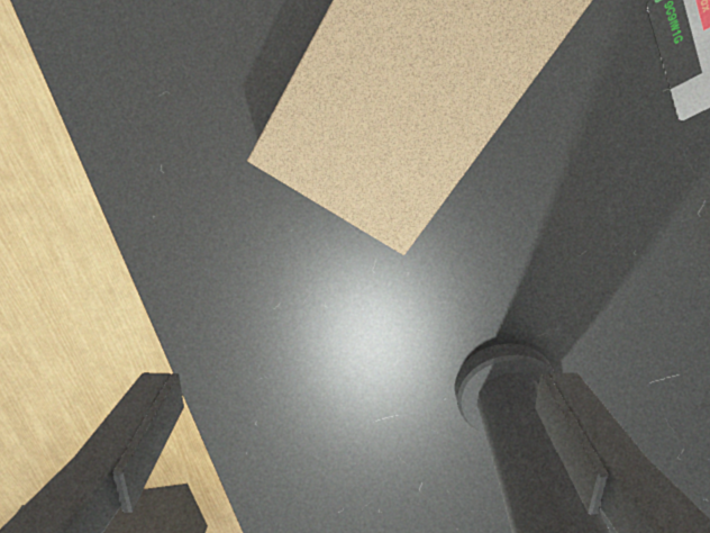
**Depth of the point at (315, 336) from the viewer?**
approximately 0.436 m

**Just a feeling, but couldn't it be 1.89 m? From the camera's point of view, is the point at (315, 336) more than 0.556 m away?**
no

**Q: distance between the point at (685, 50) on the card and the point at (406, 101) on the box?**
approximately 0.195 m

